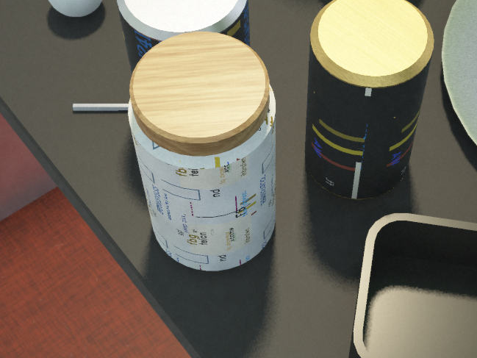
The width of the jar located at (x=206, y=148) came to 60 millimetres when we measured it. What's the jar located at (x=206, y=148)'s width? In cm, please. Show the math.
Physical size ~ 6.0 cm (from the question)
So the width is 6.0 cm.
